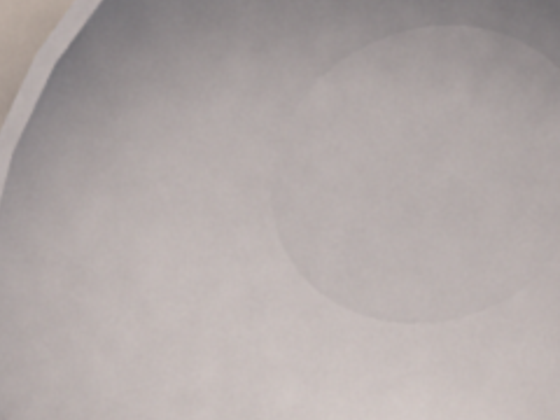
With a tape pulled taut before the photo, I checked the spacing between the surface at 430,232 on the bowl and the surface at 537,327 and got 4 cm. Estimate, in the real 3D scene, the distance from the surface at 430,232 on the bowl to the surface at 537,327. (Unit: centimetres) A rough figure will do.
4 cm
